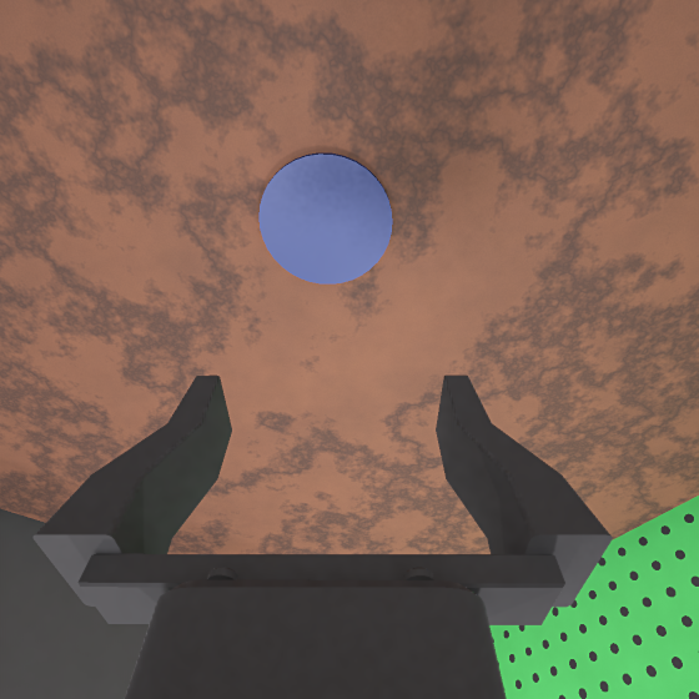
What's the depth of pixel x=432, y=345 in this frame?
34.3 cm
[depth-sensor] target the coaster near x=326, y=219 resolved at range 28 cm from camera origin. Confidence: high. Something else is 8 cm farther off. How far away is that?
36 cm
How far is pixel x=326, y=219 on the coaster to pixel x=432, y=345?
12.9 cm
